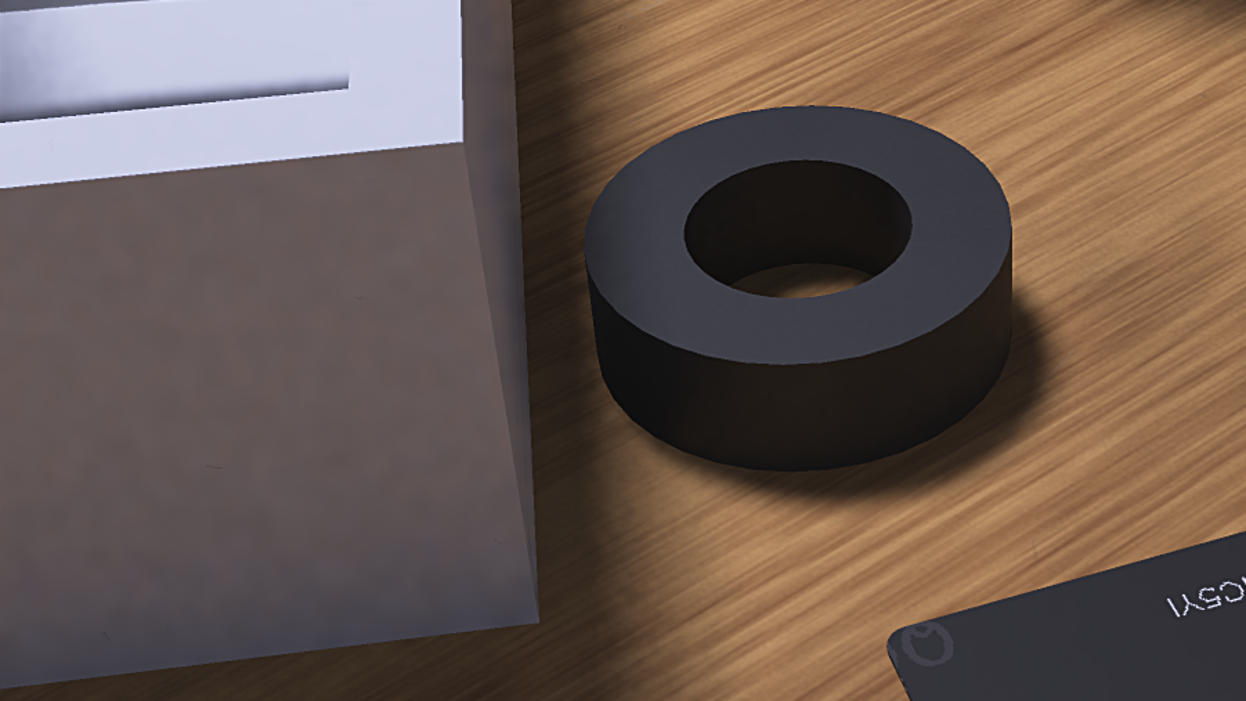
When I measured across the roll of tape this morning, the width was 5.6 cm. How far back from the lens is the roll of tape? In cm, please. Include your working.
Actual span = 5.6 cm (as stated)
Edge pixels: (589, 288), (1011, 288)
Apparent span = 1011 - 589 = 422 px
Focal length ≈ 2650 px
Distance = focal length · actual span / apparent span = 2650 · 5.6 / 422 = 35.2 cm
